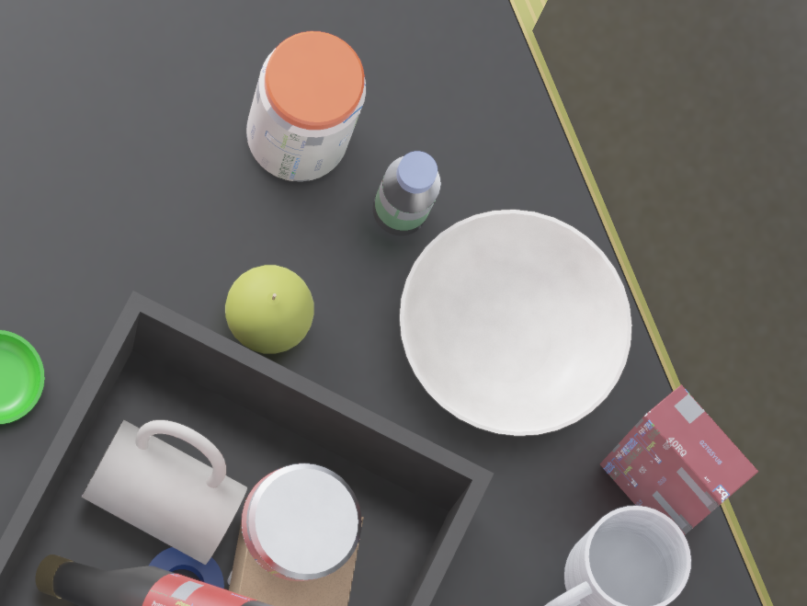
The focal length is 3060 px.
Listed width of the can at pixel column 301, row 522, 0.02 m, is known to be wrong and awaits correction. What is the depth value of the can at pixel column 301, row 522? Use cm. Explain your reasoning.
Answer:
Real size ~ 8.8 cm
Edge pixels: (244, 536), (359, 508)
Size in pixels = sqrt((359 - 244)**2 + (536 - 508)**2) = 118 px
Depth = focal length * real size / size in pixels = 3060 * 8.8 / 118 = 228.2 cm
